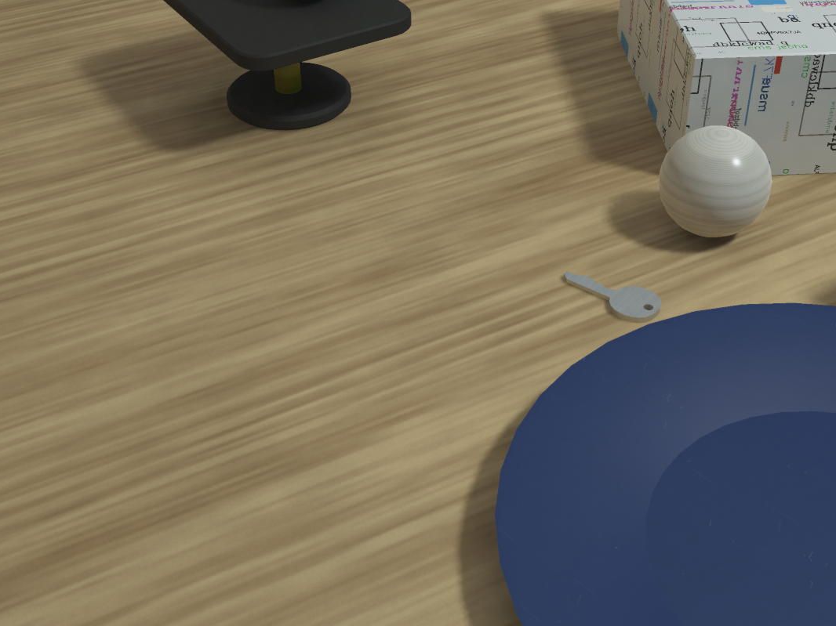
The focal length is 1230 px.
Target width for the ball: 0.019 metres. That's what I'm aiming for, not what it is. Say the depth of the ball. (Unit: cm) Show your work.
Real span: about 4.7 cm
Edge pixels: (659, 181), (771, 181)
Span in pixels = 771 - 659 = 112 px
Depth = focal length * real span / span in pixels = 1230 * 4.7 / 112 = 51.6 cm
